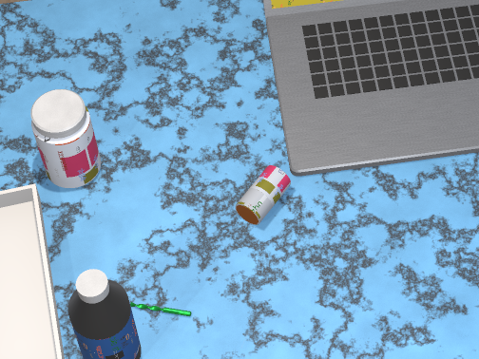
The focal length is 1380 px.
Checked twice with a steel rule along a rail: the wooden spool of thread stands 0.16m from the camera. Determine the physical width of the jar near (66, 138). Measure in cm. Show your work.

Depth ≈ 148.3 cm
Edge pixels: (38, 146), (92, 130)
Size in the image = √((92 - 38)² + (146 - 130)²) = 56 px
Actual size = depth × size in the image / focal length = 148.3 × 56 / 1380 = 6.0 cm
